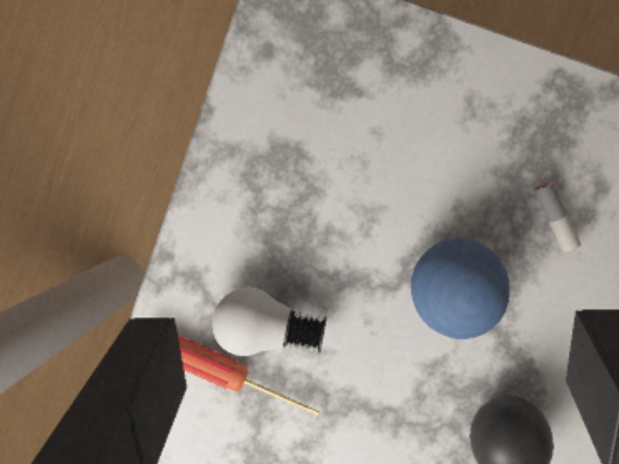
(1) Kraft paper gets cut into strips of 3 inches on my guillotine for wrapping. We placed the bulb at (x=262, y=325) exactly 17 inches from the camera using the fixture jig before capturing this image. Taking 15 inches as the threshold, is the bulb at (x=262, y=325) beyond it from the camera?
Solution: yes
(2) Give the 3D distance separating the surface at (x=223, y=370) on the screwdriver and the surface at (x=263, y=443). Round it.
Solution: approximately 3 inches
